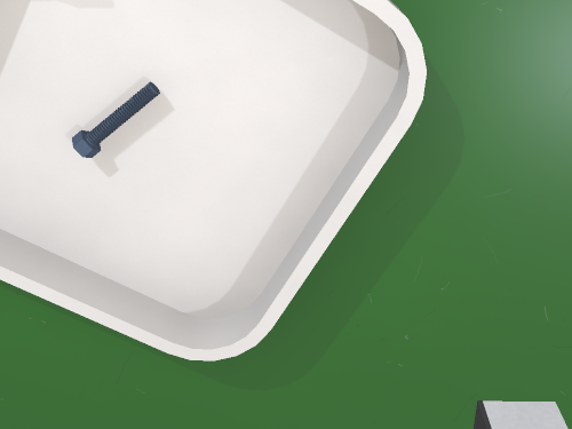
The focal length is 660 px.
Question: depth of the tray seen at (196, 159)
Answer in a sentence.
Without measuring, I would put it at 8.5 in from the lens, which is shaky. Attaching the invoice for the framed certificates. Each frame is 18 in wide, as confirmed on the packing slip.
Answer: I'd say 10.5 in.

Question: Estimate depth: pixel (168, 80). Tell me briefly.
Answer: Close to 10 in.

